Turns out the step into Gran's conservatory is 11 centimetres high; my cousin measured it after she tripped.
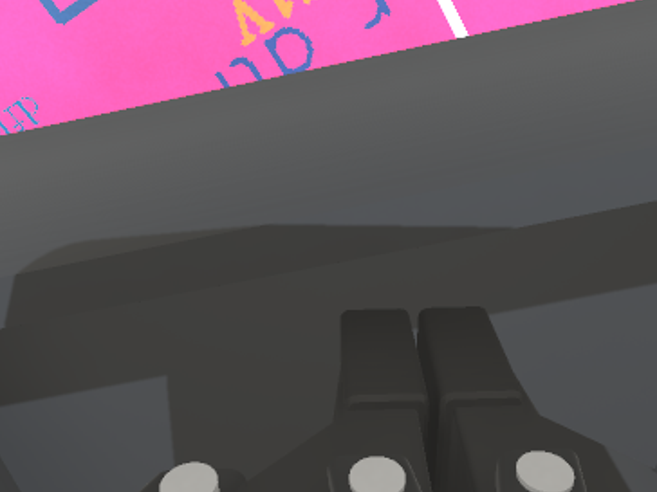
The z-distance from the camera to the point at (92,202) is 9 centimetres.
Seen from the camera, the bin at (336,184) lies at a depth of 7 centimetres.
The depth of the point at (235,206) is 7 centimetres.
